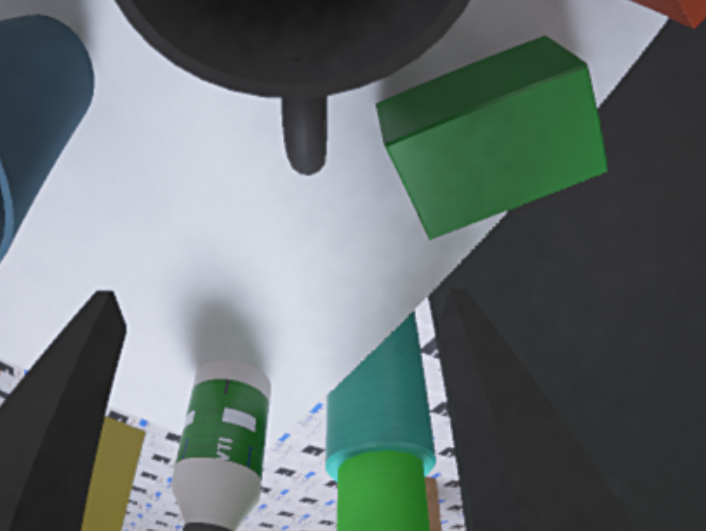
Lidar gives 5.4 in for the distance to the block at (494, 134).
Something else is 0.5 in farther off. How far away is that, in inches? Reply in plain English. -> Going by the figure you gave, it's 5.9 in.
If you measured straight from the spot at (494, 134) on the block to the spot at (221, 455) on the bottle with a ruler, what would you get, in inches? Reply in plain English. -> 7.3 in
